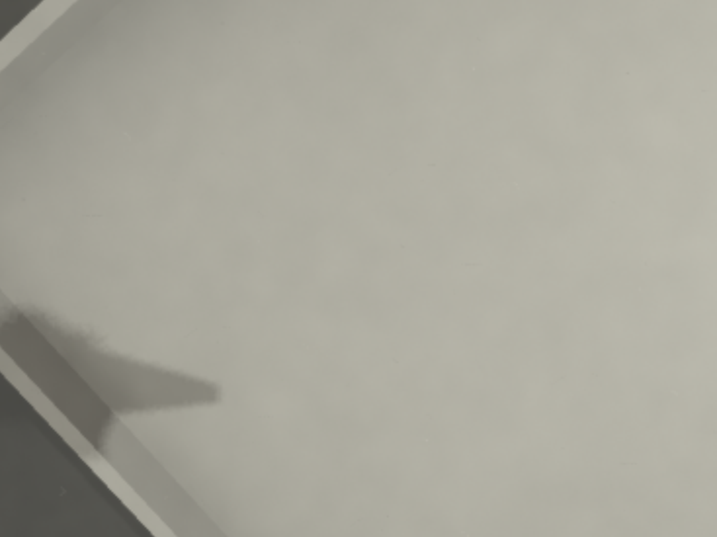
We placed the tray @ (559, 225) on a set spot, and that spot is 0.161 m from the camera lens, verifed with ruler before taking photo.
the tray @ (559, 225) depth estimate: 0.161 m.
